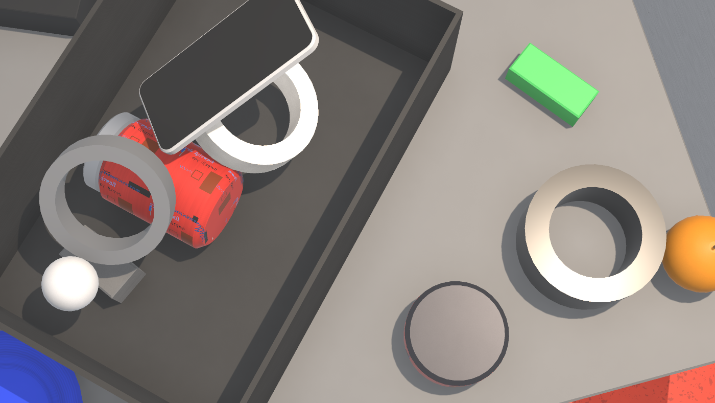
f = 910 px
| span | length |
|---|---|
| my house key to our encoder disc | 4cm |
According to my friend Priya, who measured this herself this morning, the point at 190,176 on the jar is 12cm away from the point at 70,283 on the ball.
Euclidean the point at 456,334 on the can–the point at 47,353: 30cm
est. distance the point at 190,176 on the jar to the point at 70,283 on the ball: 12cm
